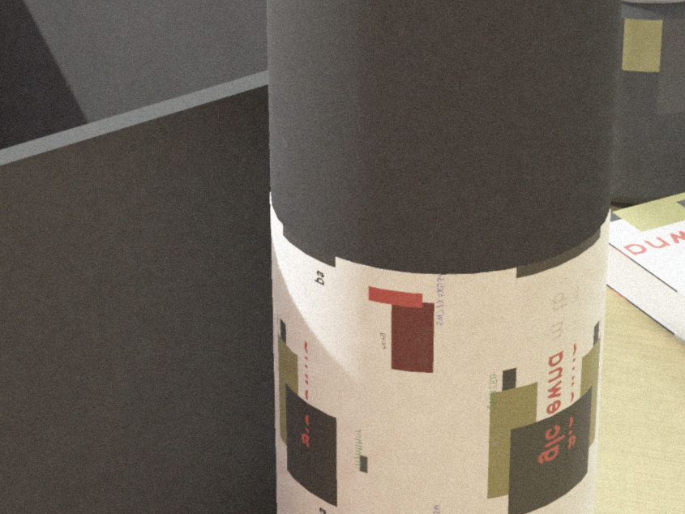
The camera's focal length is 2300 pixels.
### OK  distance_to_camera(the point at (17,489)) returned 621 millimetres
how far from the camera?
621 millimetres

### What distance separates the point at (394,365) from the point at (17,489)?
~118 millimetres

